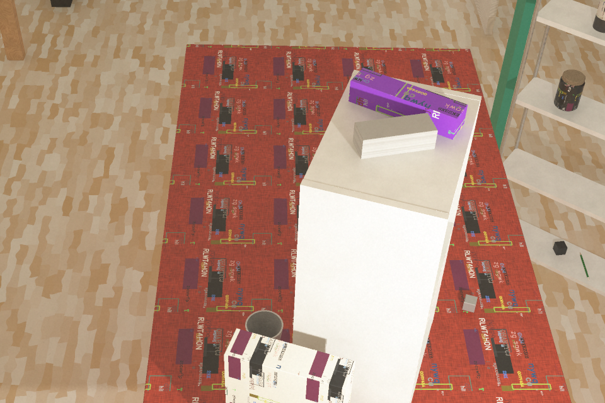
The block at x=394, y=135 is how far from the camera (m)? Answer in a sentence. It's about 1.29 m away.
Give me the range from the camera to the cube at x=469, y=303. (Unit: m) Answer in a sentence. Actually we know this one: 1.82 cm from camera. That 1.82 cm doesn't fit this picture. I'd estimate 1.82 m.
